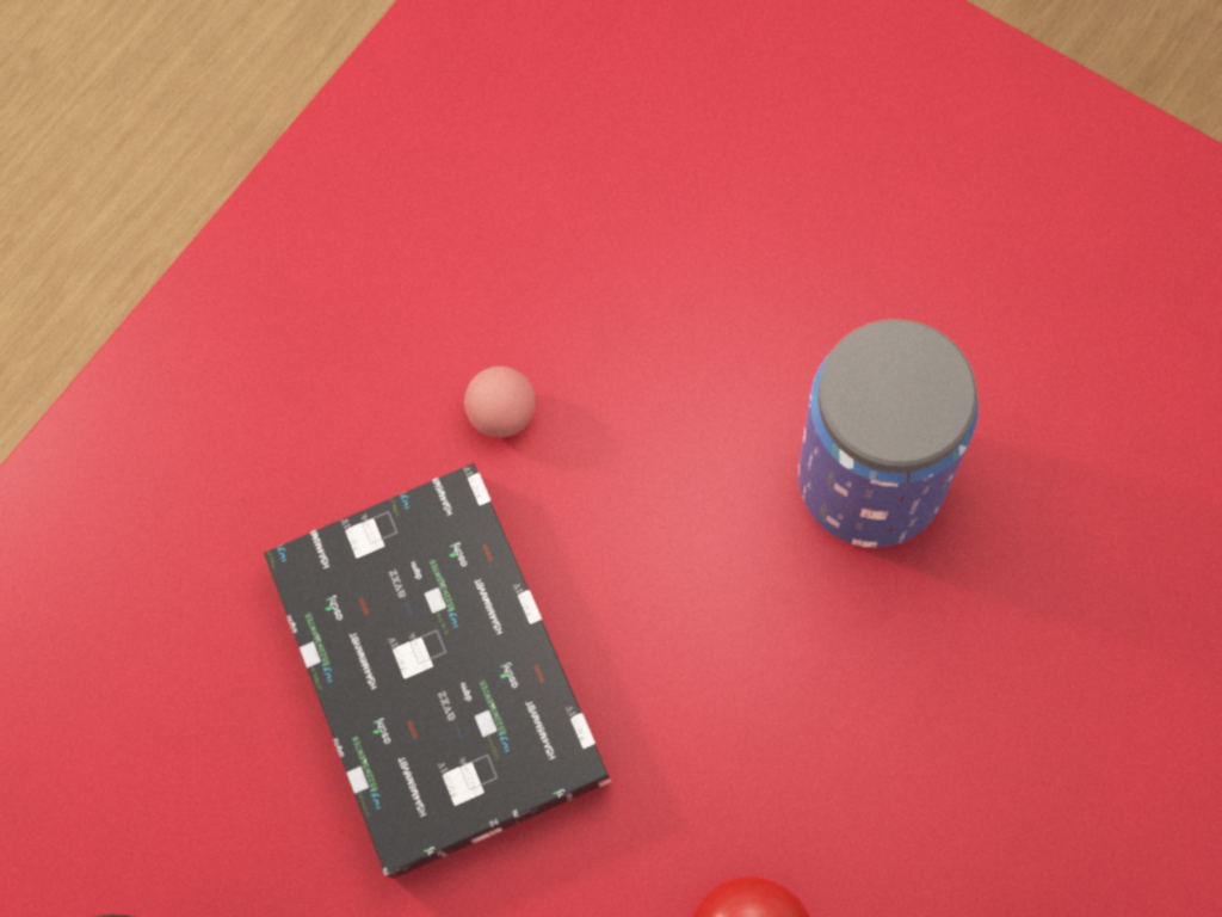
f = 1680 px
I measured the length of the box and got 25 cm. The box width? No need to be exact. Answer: ~16 cm
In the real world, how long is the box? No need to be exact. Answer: 25 cm
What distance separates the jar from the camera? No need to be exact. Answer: ~105 cm
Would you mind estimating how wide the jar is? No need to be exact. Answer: ~10 cm
